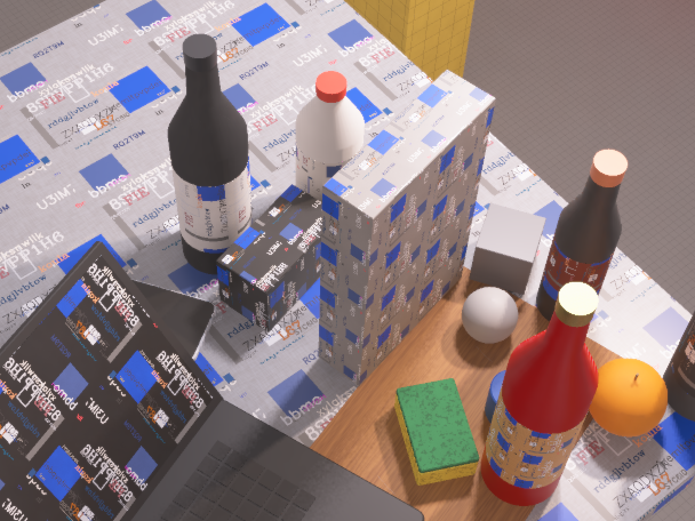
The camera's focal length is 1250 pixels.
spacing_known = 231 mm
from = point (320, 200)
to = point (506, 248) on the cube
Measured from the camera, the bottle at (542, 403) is 1180 mm away.
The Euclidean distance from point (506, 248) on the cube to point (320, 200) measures 231 mm.
